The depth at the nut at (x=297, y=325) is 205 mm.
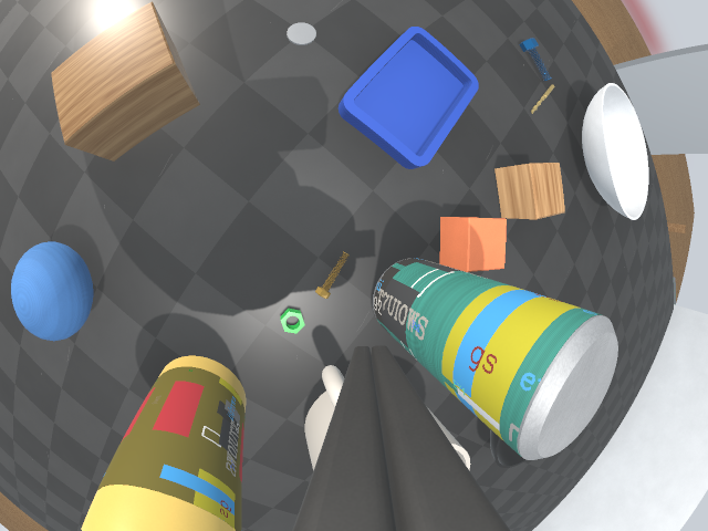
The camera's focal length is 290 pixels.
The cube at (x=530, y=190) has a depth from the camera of 201 mm.
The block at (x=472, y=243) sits 194 mm from the camera.
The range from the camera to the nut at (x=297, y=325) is 205 mm.
